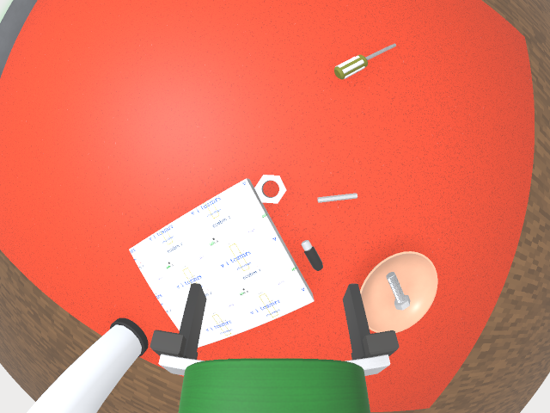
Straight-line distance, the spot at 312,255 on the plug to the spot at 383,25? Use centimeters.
Around 42.4 centimeters, point to point.

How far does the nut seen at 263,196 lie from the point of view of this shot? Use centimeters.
Maybe 32.9 centimeters.

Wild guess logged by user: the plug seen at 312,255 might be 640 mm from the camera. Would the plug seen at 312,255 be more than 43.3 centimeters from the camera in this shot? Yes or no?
No

